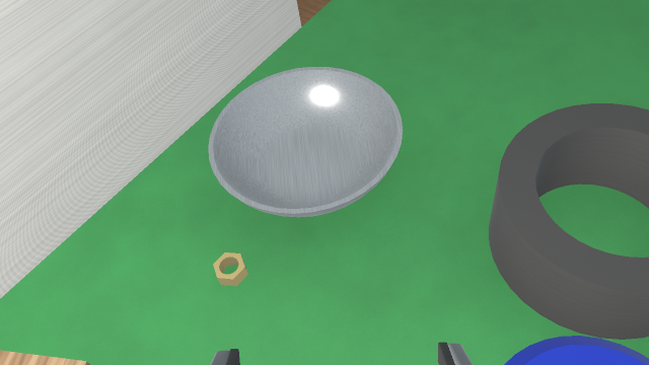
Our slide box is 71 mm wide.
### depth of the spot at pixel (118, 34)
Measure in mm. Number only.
626

